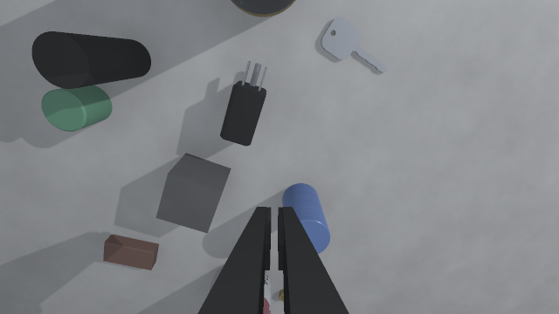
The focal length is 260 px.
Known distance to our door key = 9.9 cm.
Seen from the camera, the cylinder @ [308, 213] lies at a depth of 20.1 cm.
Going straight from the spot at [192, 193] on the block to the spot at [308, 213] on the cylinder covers 9.2 cm.
